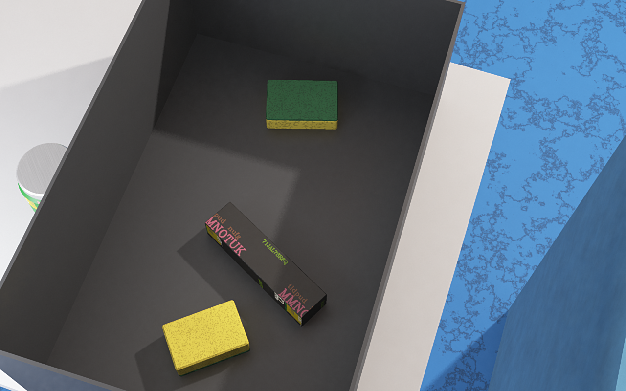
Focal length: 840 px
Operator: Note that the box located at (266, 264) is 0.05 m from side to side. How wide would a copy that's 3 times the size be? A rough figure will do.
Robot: 0.15 m
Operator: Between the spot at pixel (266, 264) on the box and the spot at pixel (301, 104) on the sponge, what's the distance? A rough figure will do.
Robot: 0.24 m
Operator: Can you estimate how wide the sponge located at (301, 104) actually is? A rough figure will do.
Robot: 0.07 m
